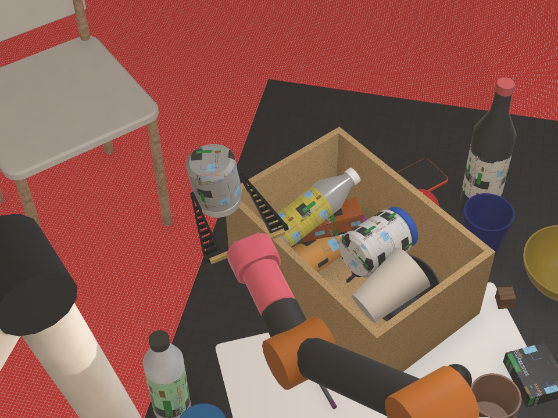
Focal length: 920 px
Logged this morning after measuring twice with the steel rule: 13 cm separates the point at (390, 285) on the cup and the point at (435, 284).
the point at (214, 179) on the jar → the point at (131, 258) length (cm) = 121
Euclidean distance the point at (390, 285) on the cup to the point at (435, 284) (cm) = 13
